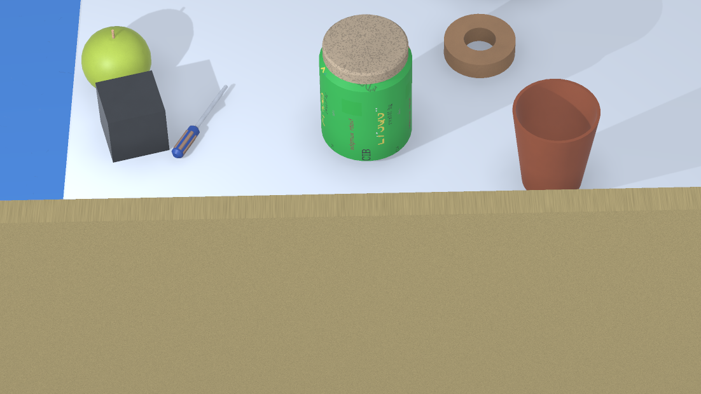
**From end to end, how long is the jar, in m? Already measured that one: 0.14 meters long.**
The longest visible dimension of the jar is 0.14 meters.

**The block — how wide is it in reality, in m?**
For the block, the width is 0.06 meters.

